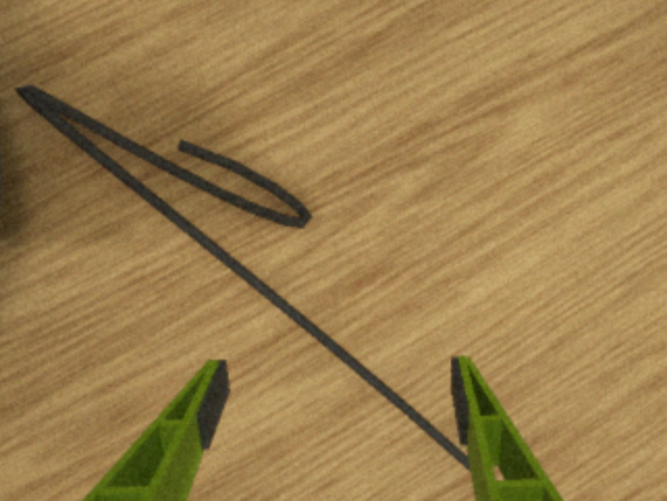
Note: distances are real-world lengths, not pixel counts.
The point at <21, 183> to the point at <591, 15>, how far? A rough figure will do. It's about 19cm.
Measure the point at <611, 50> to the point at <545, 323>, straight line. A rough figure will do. I'd say 10cm.
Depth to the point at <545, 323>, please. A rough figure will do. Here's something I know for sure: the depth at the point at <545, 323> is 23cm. It's 23cm, as stated.
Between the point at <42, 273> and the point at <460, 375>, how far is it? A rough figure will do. I get 14cm.
